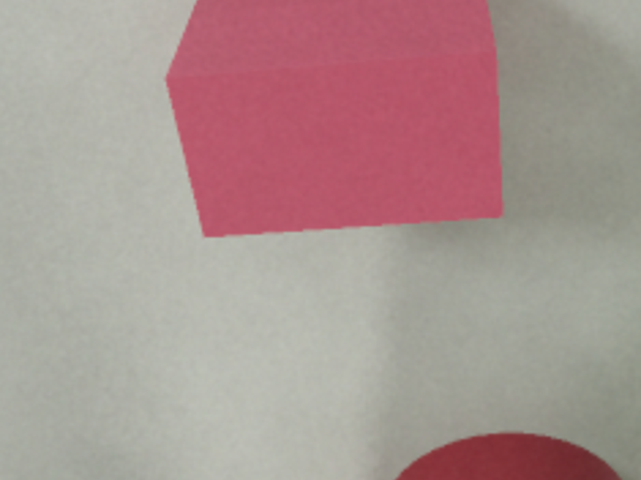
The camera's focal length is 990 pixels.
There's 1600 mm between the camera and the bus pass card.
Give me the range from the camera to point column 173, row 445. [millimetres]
316 mm
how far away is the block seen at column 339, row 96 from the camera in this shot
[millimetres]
180 mm
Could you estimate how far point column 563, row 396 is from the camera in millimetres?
293 mm
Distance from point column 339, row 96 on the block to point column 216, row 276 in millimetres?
104 mm
